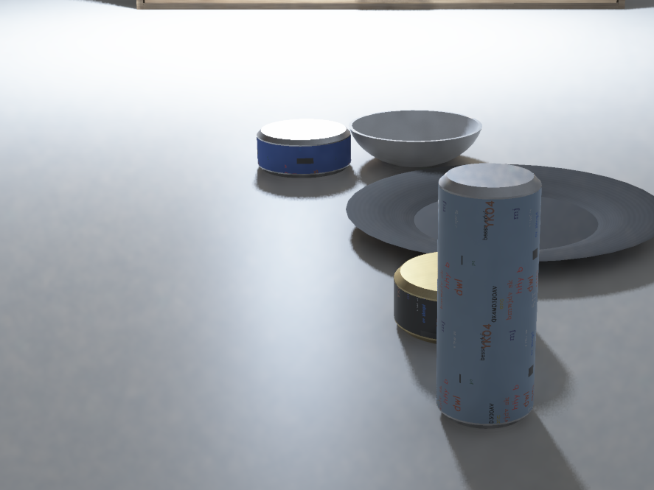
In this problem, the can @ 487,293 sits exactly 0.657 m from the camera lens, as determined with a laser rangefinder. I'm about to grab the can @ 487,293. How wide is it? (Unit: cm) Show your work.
Depth = 65.7 cm (your figure)
Edges: (437, 295), (536, 296)
Apparent size = sqrt((536 - 437)^2 + (296 - 295)^2) = 99 px
Focal length ≈ 1260 px
Real size = depth * apparent size / focal length = 65.7 * 99 / 1260 = 5.2 cm
